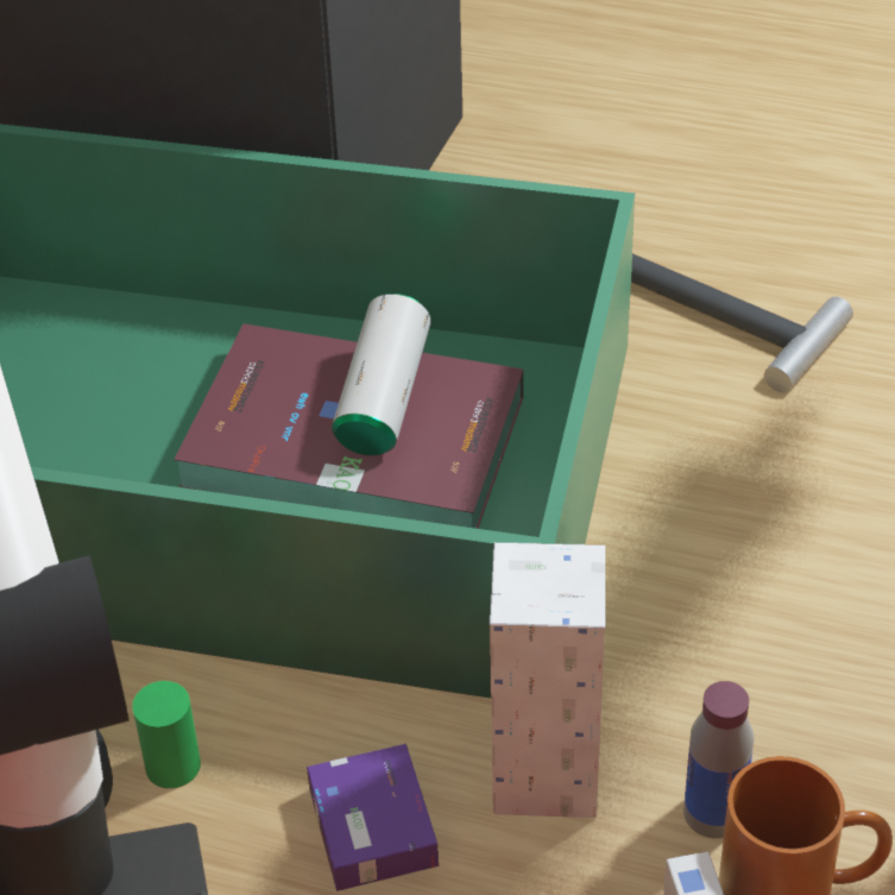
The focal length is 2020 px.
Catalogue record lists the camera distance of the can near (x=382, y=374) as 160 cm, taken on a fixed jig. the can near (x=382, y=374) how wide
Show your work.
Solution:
Distance ≈ 160.0 cm, as given
Opposite edges: (351, 365), (413, 383)
Apparent span = √((413 - 351)² + (383 - 365)²) = 65 px
True span = distance × apparent span / focal length = 160.0 × 65 / 2020 = 5.1 cm
